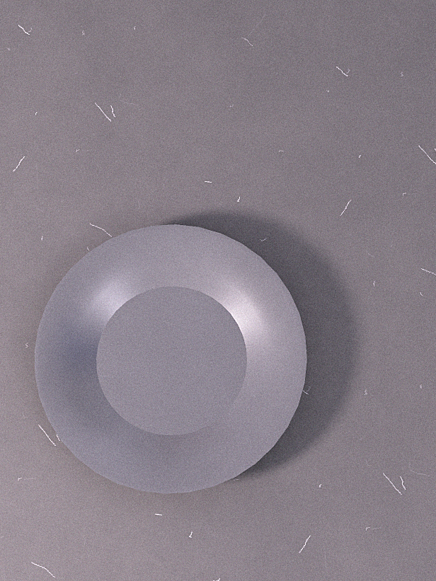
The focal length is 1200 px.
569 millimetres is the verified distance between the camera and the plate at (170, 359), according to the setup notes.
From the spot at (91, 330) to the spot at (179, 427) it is 62 millimetres.
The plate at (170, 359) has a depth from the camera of 569 millimetres.
